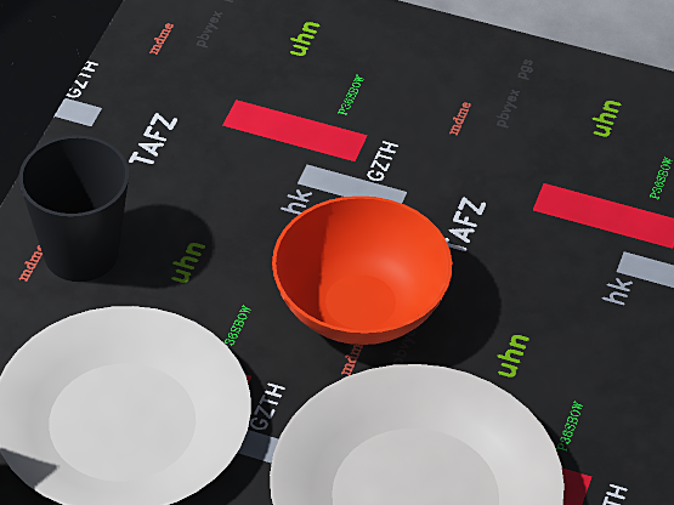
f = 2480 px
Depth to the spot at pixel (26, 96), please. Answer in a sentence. I'd estimate 3.46 m.
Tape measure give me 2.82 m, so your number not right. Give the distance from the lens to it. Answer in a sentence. It's 2.82 m, as stated.
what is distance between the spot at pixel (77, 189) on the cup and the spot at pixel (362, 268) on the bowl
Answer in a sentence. I get 0.2 m.
